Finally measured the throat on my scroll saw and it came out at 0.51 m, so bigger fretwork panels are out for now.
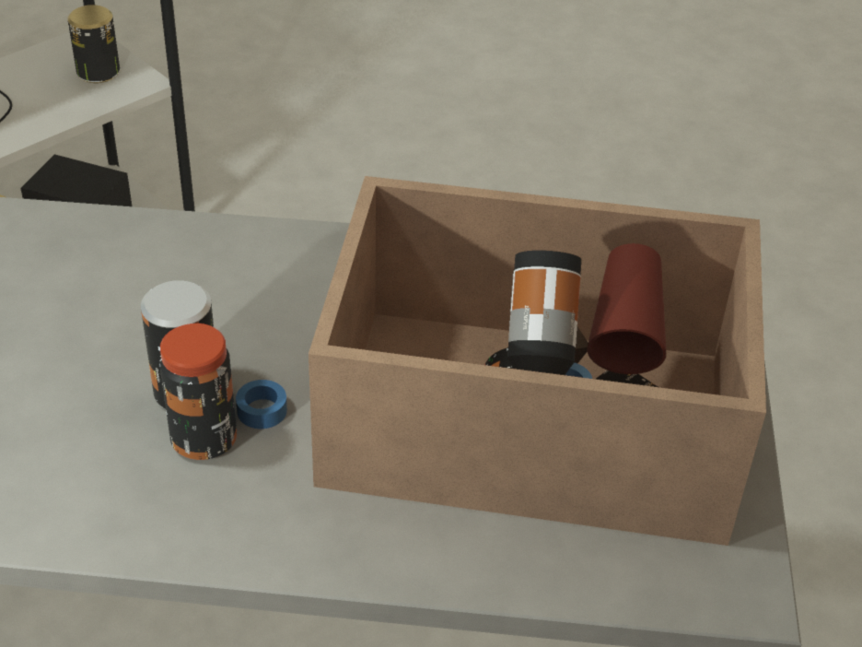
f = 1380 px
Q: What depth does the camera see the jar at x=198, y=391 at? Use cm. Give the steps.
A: Real size ≈ 6.2 cm
Opposite edges: (164, 394), (232, 388)
Apparent size = √((232 − 164)² + (394 − 388)²) = 68 px
Distance = focal length × real size / apparent size = 1380 × 6.2 / 68 = 125.8 cm
